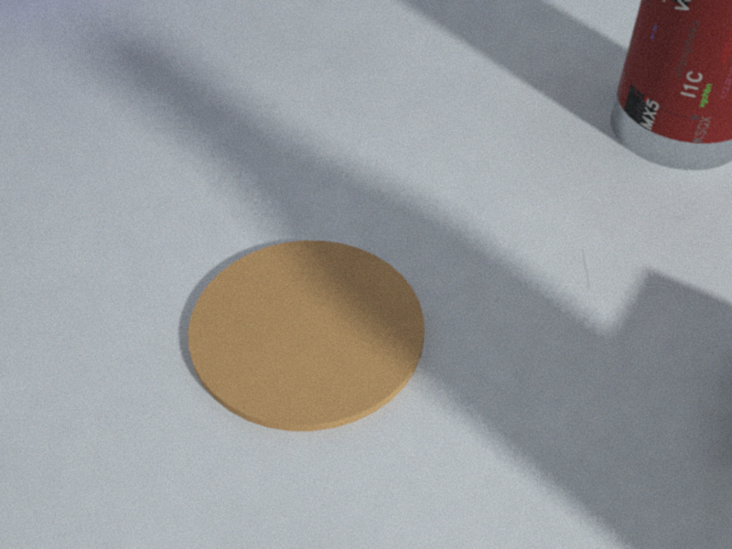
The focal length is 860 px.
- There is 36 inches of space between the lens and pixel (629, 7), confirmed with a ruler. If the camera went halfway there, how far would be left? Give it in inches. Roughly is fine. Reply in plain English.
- That comes to 18 inches.
